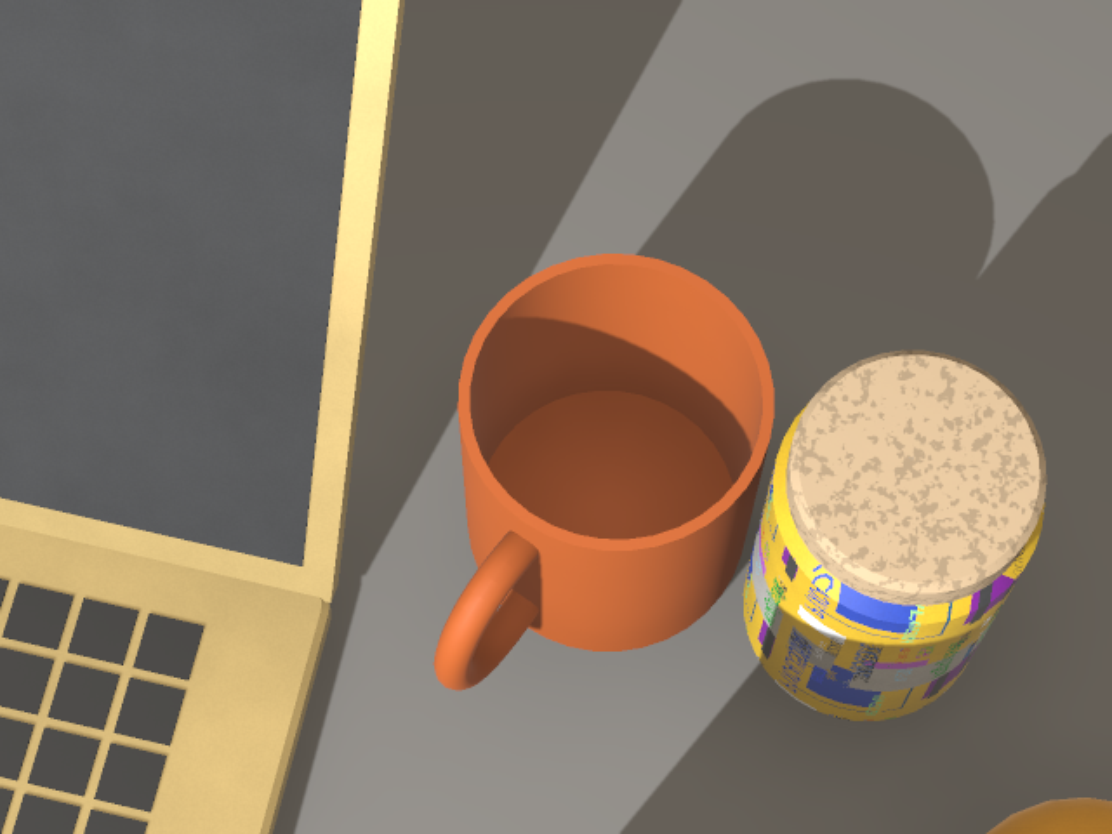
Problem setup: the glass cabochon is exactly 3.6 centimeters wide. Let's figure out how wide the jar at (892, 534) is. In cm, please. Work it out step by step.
Depth ~ 66.9 cm
Edge pixels: (776, 467), (1003, 602)
Span in the image = sqrt((1003 - 776)**2 + (602 - 467)**2) = 264 px
Focal length ~ 2700 px
Physical span = depth * span in the image / focal length = 66.9 * 264 / 2700 = 6.5 cm
